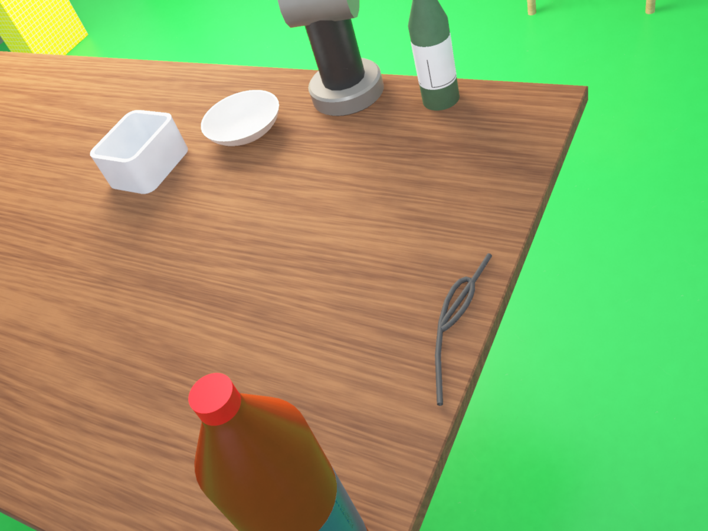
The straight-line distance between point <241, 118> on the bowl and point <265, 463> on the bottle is 86 cm.
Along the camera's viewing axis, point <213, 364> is 87 cm out.
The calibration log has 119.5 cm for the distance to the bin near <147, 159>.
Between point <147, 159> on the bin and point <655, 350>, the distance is 114.2 cm.
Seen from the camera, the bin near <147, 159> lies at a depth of 119.5 cm.
